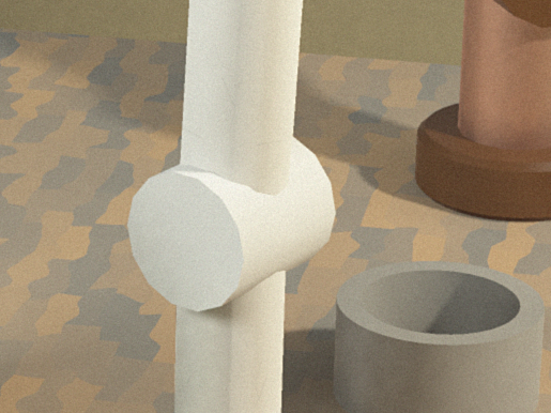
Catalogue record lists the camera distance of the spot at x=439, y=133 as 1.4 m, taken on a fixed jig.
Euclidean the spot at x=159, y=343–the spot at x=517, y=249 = 0.19 m
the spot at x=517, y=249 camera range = 1.35 m
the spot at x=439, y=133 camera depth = 1.4 m
